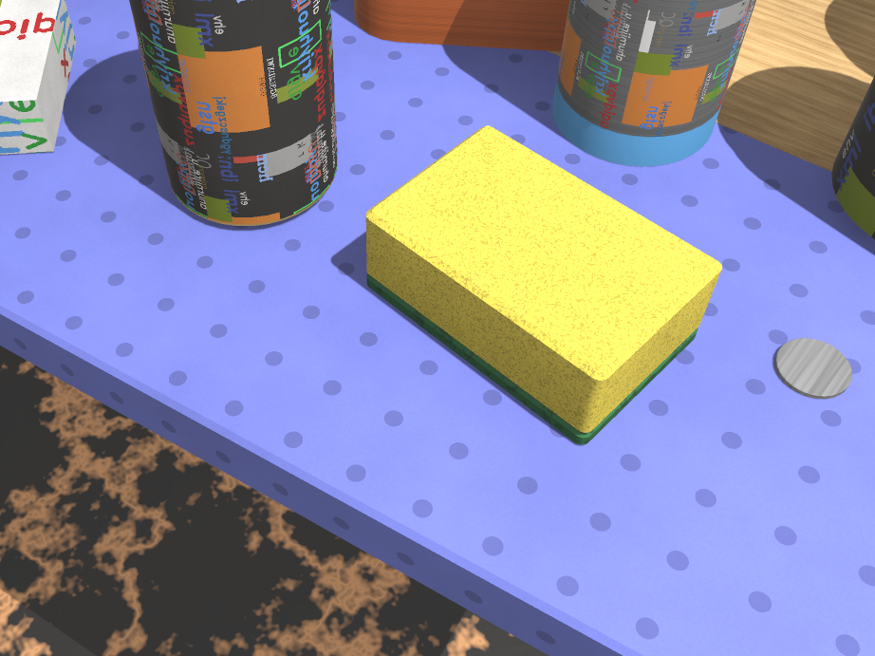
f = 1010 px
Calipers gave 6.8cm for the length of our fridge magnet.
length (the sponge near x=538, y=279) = 10.1cm
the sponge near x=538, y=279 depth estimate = 30.6cm
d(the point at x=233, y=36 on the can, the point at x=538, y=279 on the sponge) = 11.9cm
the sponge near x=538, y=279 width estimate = 6.9cm
